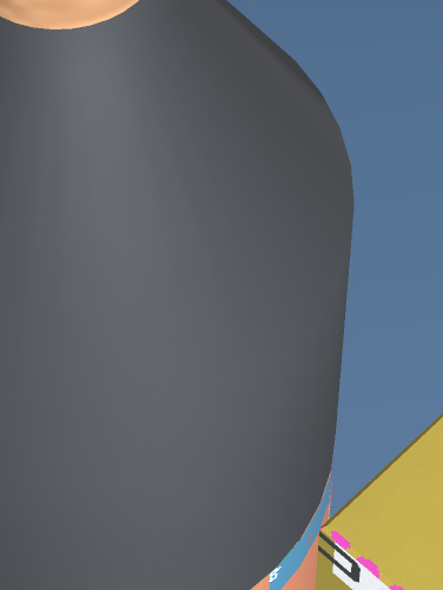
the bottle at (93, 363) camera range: 0.381 m
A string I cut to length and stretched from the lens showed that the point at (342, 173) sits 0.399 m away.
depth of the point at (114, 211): 0.36 m
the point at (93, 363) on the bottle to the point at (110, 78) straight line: 0.046 m
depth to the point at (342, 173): 0.399 m
